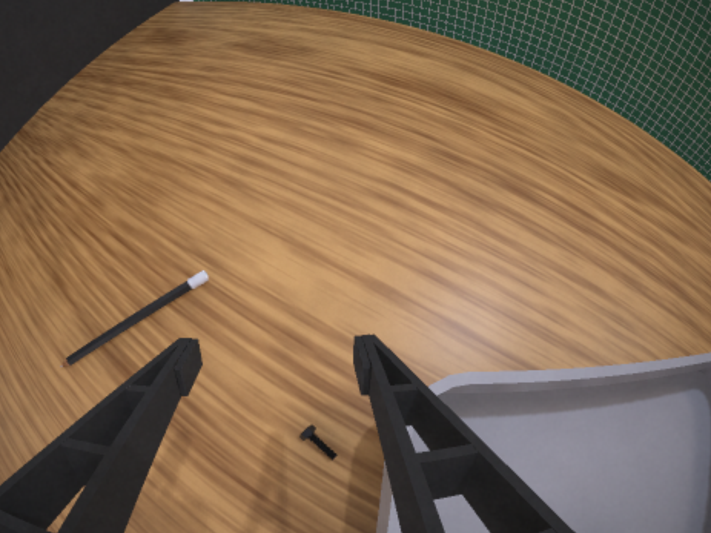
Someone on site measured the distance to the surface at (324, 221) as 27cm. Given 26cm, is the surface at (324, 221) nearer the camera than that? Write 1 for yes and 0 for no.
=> 0
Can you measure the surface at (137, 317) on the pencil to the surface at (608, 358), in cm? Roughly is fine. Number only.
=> 37
